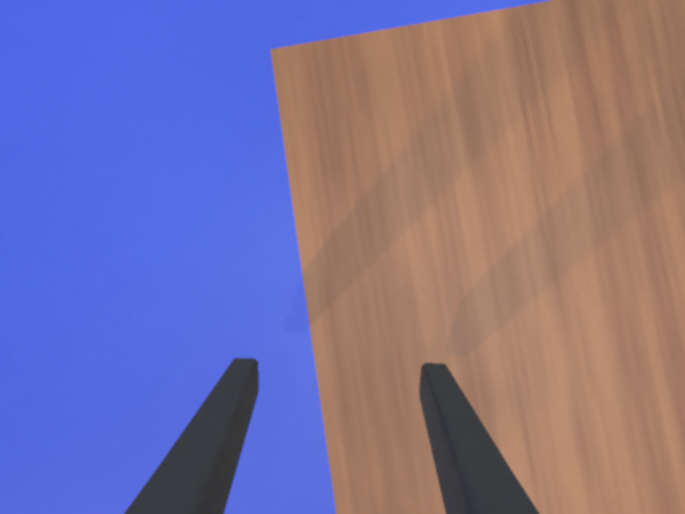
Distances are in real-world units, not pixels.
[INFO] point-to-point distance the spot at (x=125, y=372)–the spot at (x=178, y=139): 6.9 cm.
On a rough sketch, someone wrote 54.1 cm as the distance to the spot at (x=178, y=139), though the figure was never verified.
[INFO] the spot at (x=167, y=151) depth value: 13.6 cm.
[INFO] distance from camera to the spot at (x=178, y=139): 13.6 cm.
